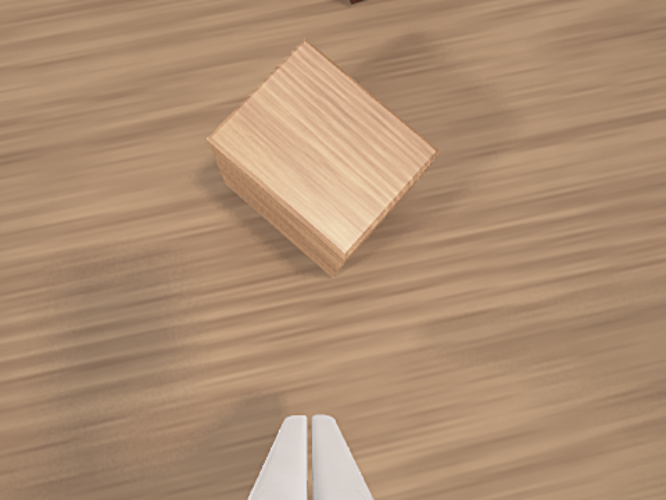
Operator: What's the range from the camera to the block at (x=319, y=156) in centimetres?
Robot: 13.1
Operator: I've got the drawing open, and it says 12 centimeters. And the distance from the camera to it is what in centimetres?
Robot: 12
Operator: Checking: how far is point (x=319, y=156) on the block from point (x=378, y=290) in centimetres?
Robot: 5.1
